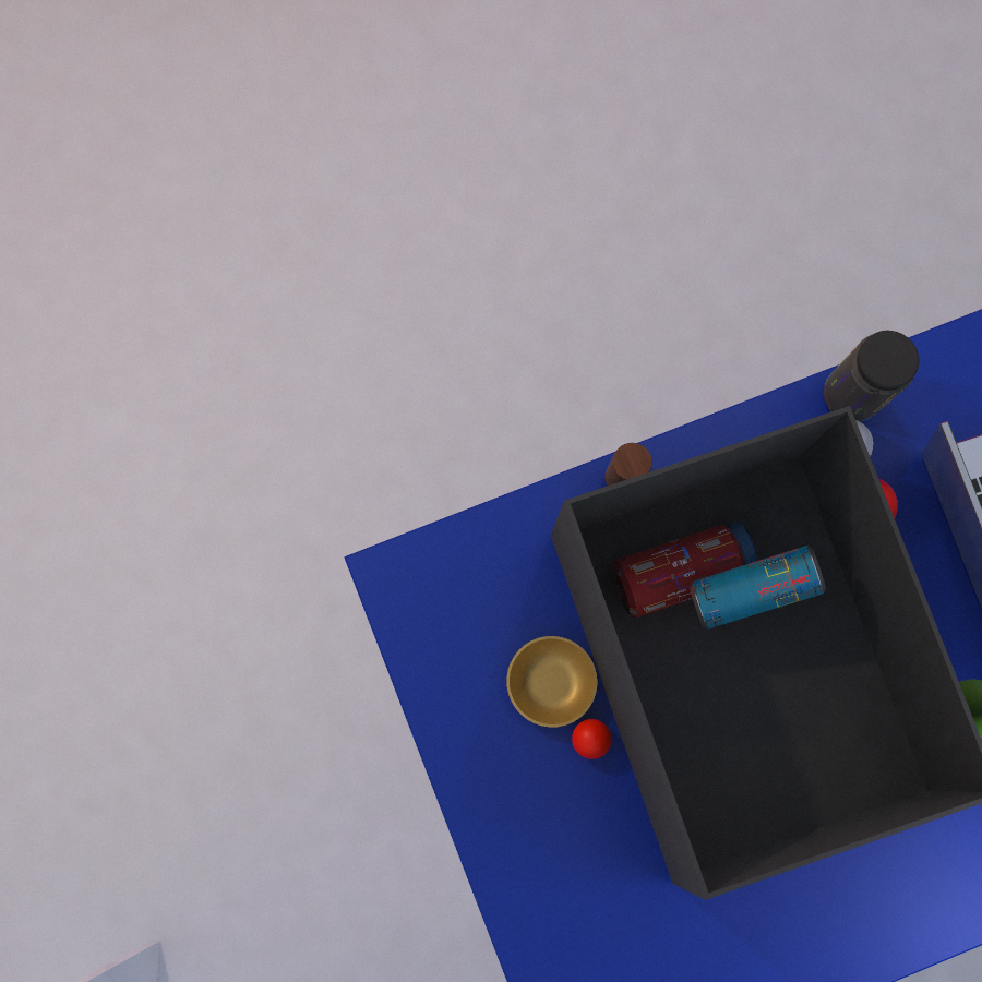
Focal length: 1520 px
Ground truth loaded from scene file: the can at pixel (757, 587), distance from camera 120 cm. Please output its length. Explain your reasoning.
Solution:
Distance from the camera = 120.0 cm (your figure)
Endpoints: (695, 606), (819, 568)
Size in the image = √((819 − 695)² + (606 − 568)²) = 130 px
Actual size = distance from the camera × size in the image ÷ focal length = 120.0 × 130 ÷ 1520 = 10.3 cm
